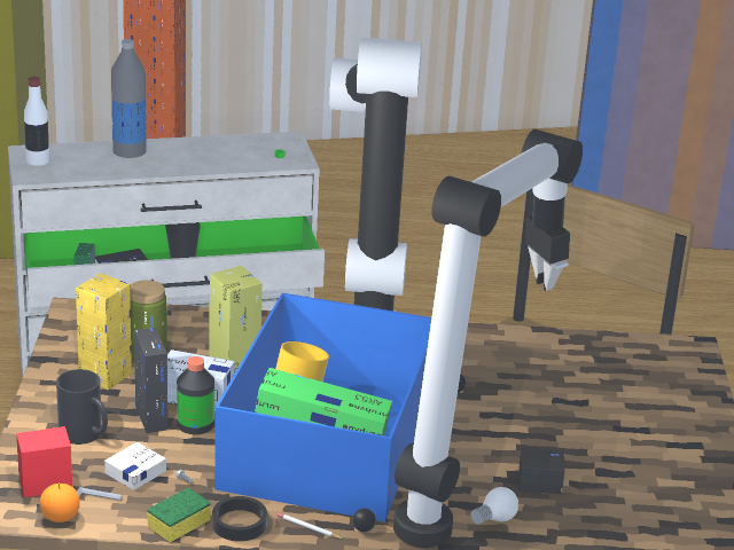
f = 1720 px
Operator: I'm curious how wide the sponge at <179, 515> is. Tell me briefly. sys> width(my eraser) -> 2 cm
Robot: roughly 6 cm
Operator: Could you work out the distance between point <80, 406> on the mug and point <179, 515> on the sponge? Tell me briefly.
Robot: Estimated: 31 cm.
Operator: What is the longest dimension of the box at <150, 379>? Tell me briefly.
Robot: 19 cm.
